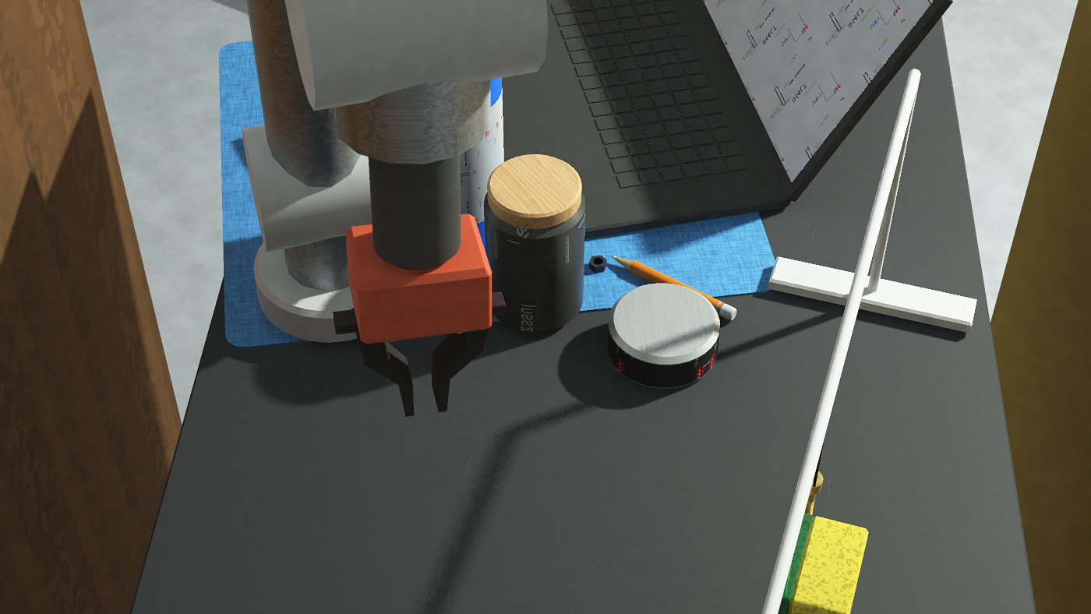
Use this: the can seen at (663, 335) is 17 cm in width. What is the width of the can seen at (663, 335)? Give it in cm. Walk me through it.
Actual span ≈ 17.0 cm (given)
So the width is 17.0 cm.
